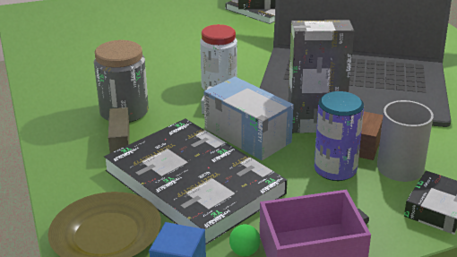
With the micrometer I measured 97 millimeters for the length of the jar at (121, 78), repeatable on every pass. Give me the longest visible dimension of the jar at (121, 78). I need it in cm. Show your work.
Physical size = 9.7 cm, as given
There's nothing to calculate: the length is 9.7 cm.
